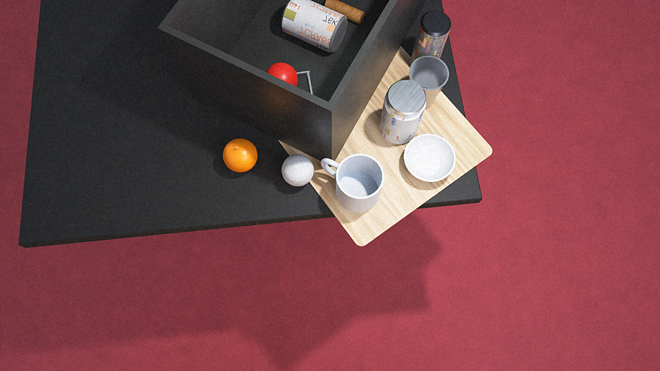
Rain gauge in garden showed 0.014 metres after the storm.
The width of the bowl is 0.09 metres.
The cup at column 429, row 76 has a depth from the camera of 0.978 metres.
